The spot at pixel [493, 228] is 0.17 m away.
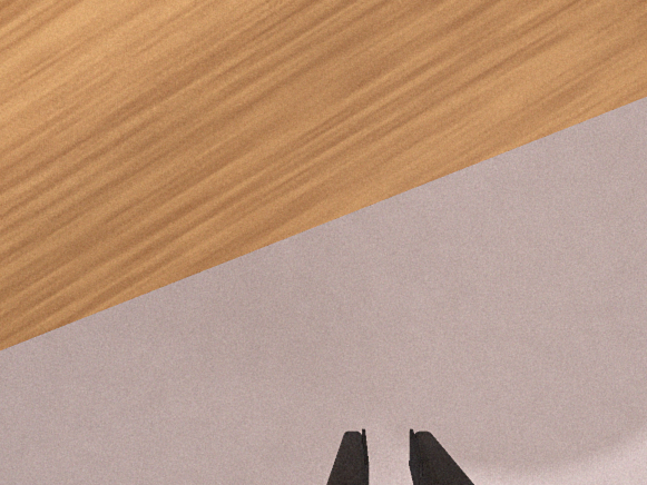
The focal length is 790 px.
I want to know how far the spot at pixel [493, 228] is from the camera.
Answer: 0.17 m.
